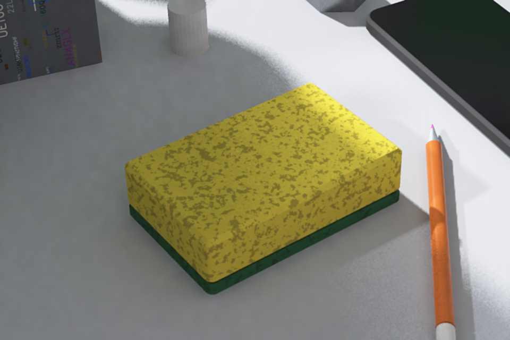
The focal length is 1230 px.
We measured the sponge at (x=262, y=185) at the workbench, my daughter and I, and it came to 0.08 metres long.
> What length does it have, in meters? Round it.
0.08 metres
